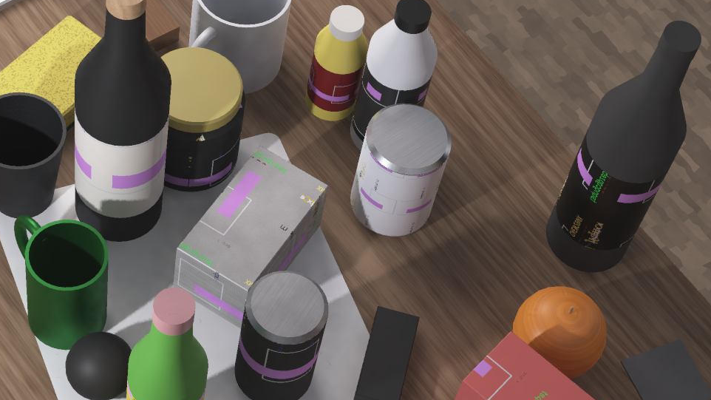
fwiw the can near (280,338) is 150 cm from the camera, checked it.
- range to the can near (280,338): 150 cm
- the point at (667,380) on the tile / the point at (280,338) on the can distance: 41 cm
